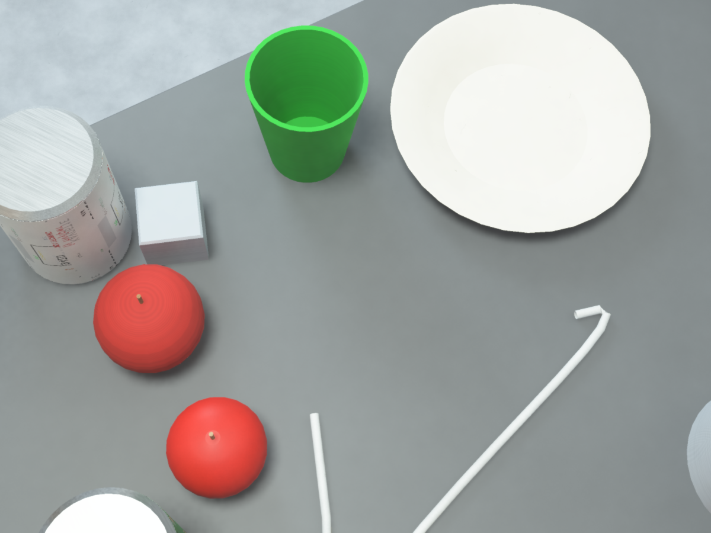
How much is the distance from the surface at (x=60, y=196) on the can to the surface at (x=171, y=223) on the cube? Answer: 3 inches
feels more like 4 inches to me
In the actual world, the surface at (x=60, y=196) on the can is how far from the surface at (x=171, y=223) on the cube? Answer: 3 inches
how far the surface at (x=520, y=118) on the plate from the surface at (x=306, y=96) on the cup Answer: 6 inches
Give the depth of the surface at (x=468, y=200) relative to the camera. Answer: 26 inches
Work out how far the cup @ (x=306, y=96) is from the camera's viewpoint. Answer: 27 inches
